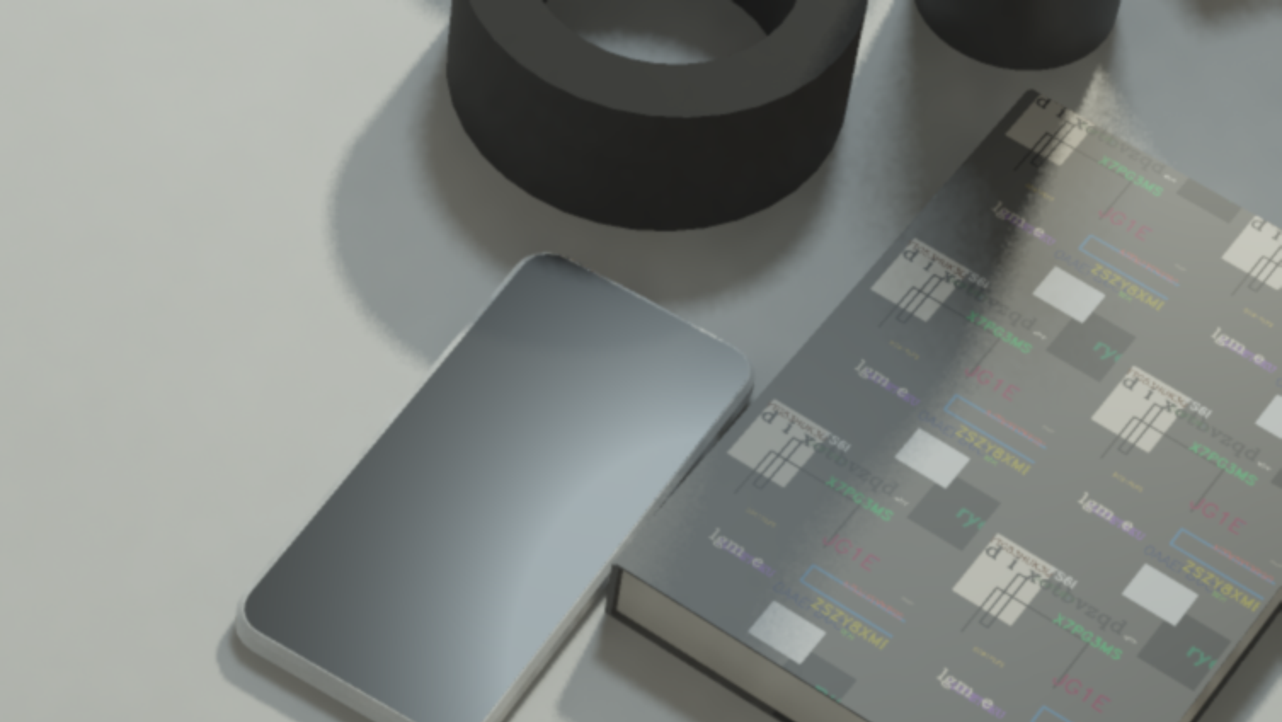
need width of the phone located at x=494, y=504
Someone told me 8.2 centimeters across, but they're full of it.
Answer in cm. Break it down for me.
Depth ≈ 115.3 cm
Opposite edges: (388, 417), (606, 585)
Span in pixels = sqrt((606 - 388)^2 + (585 - 417)^2) = 275 px
Focal length ≈ 4490 px
True span = depth * span in pixels / focal length = 115.3 * 275 / 4490 = 7.1 cm
